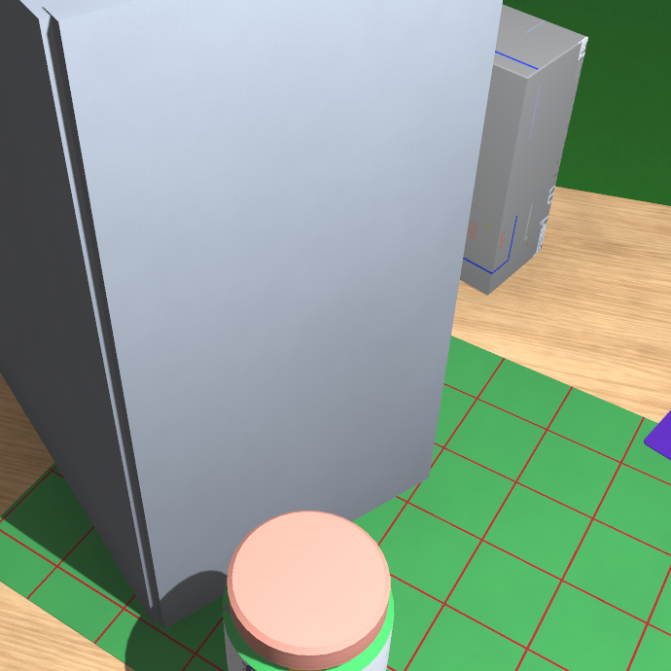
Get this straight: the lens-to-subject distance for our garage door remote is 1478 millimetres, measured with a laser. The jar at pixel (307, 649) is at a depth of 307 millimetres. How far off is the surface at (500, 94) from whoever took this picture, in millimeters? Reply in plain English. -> The depth is 498 millimetres.
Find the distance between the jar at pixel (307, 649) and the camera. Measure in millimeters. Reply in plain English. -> The answer is 307 millimetres.
